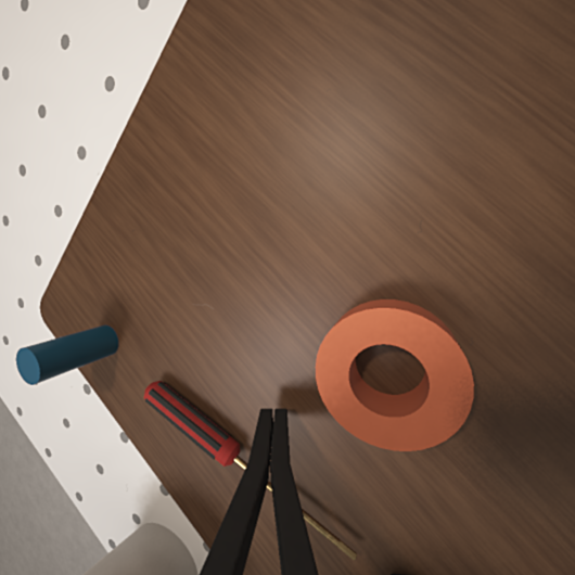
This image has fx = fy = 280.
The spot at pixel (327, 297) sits 141 millimetres from the camera.
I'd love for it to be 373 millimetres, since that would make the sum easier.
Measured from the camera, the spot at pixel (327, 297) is 141 millimetres away.
